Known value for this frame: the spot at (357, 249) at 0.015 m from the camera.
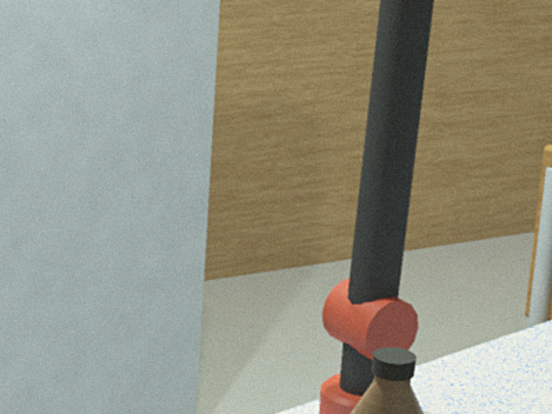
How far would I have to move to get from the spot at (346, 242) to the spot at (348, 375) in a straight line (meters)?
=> Around 3.1 m
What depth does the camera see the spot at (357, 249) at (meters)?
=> That 0.015 m doesn't fit this picture. I'd estimate 1.6 m.
